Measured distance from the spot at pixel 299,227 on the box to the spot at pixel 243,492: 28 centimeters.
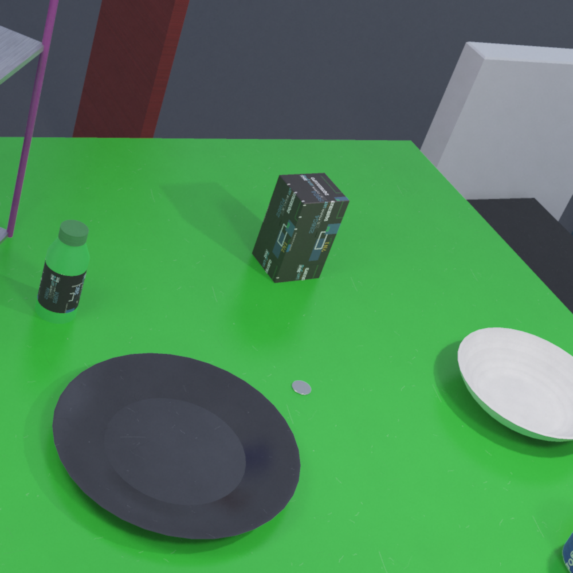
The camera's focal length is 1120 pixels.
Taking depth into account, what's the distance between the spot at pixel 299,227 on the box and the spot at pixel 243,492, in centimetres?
28 cm

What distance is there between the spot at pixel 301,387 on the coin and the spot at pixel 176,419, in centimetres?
12.2 cm

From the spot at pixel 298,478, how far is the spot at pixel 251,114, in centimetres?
166.3 cm

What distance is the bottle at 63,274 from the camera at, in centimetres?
86.3 cm

